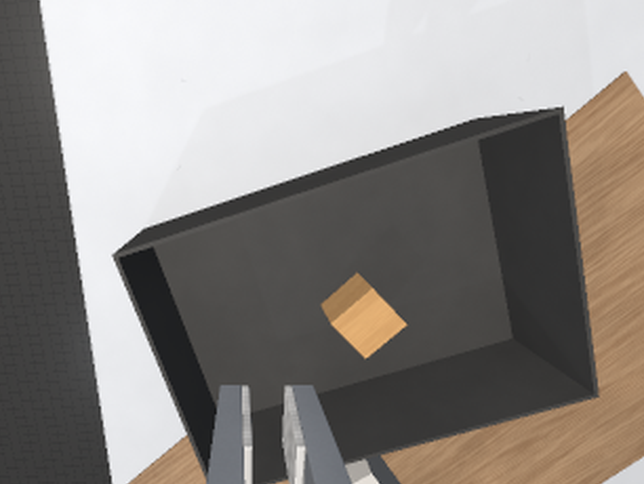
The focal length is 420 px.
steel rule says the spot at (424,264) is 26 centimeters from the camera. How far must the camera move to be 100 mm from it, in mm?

160 mm.

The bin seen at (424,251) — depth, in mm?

258 mm.

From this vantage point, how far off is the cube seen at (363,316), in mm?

228 mm.

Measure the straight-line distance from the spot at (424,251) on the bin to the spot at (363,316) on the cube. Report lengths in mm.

58 mm.

